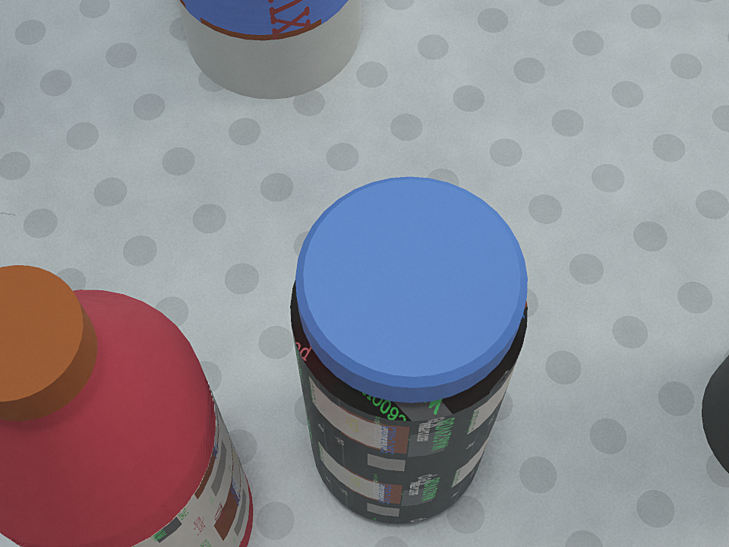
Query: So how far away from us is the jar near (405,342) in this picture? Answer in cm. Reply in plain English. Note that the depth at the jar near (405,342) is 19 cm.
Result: Relative to the camera, the jar near (405,342) sits at a depth of 19 cm.
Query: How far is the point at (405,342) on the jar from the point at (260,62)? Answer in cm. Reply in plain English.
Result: A string stretched from the point at (405,342) on the jar to the point at (260,62) would measure 16 cm.
